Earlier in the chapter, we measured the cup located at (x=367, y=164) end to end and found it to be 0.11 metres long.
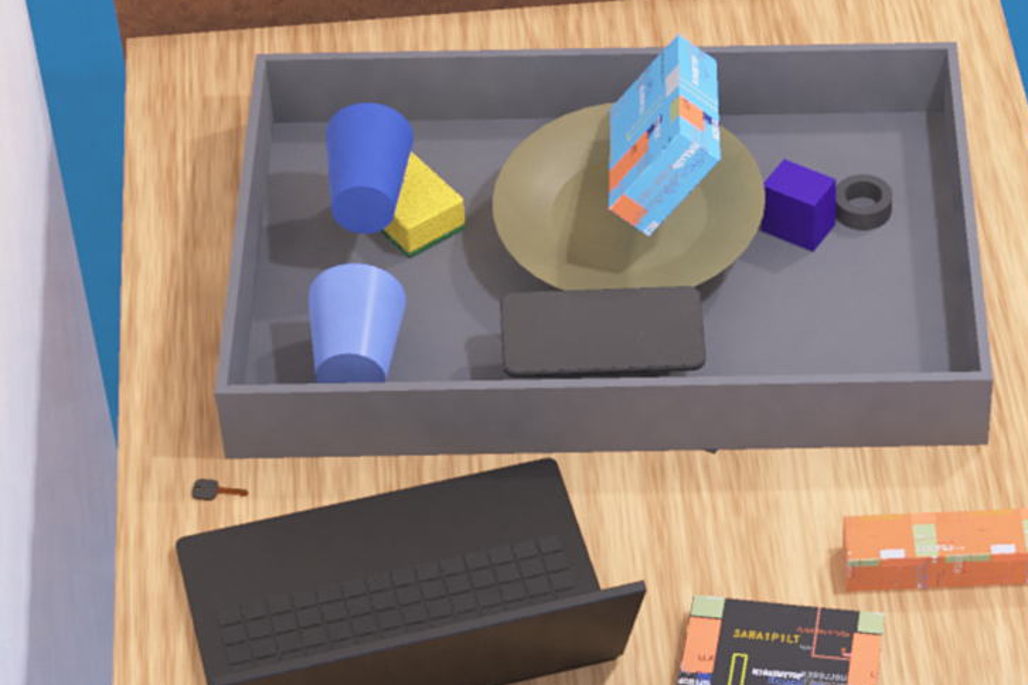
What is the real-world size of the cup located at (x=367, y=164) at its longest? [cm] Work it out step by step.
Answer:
True size ≈ 11.0 cm, as given
No estimate is needed, so the answer is 11.0 cm.
